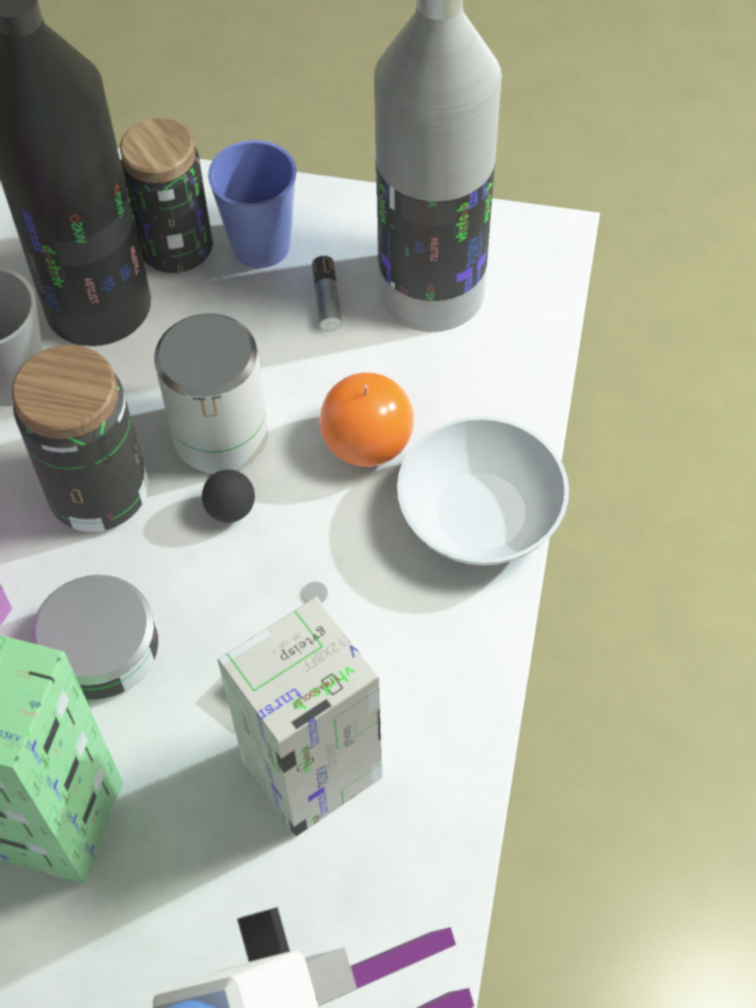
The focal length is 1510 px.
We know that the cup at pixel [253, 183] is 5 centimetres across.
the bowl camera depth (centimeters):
91
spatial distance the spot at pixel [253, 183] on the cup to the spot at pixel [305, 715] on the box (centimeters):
43
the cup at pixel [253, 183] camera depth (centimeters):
100
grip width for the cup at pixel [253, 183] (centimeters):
5
